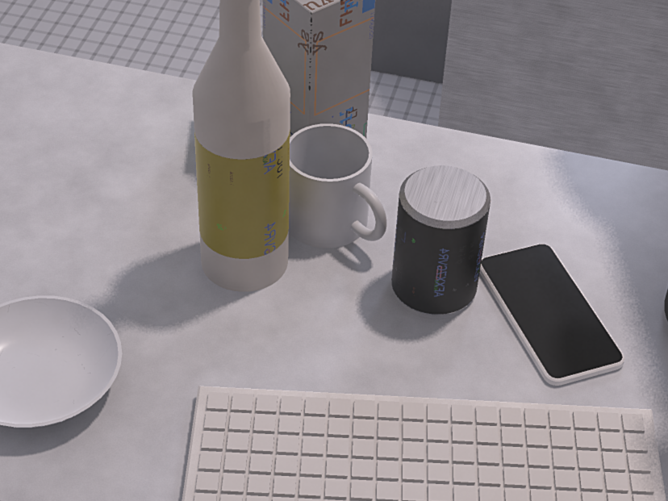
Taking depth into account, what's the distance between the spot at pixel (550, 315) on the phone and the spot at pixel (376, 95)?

176.1cm

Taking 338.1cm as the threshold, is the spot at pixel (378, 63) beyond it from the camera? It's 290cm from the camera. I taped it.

no

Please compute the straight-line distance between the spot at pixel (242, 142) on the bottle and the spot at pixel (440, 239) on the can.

17.5cm

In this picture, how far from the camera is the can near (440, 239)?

108.8cm

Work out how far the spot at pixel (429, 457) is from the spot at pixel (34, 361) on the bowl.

32.8cm

